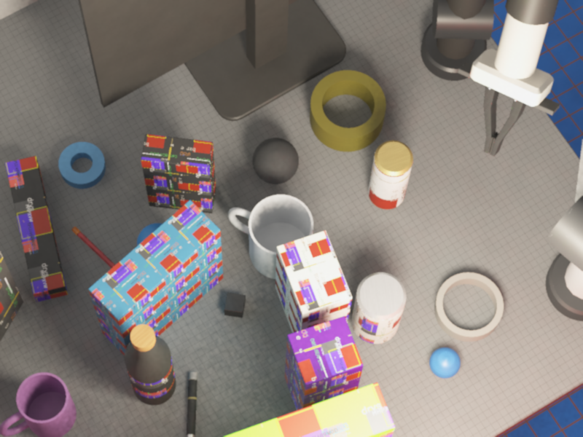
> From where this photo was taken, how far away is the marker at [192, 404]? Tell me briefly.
It's about 208 cm away.
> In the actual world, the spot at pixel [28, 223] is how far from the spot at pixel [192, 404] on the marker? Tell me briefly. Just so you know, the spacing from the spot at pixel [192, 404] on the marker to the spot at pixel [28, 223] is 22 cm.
I get 22 cm.
